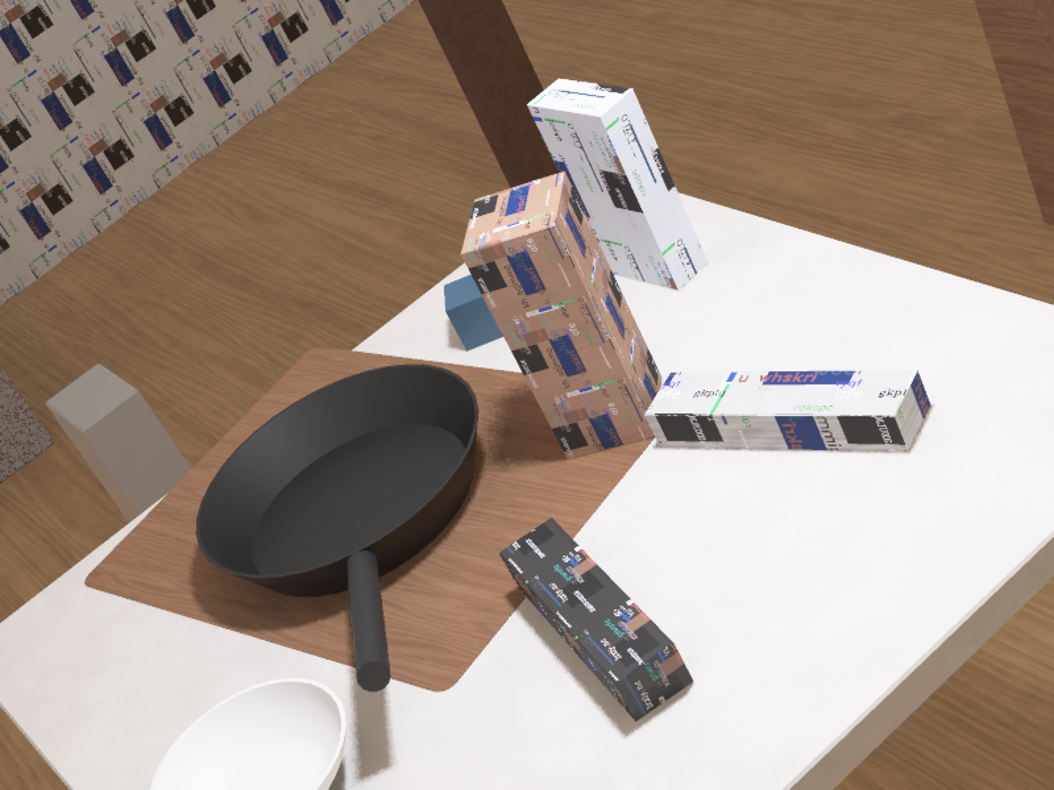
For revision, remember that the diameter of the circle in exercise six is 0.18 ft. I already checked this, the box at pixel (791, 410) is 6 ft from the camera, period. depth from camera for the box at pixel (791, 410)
6 ft
